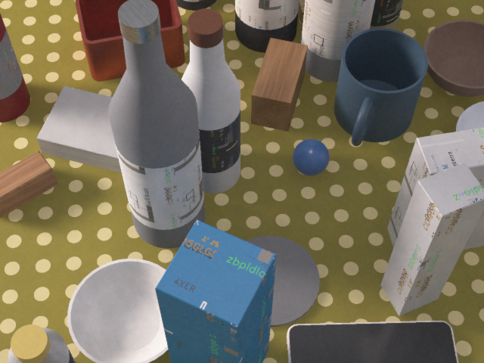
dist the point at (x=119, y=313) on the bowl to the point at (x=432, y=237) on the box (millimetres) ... 317
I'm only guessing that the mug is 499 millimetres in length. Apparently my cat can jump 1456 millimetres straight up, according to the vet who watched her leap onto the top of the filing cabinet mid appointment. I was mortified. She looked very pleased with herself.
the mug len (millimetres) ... 125
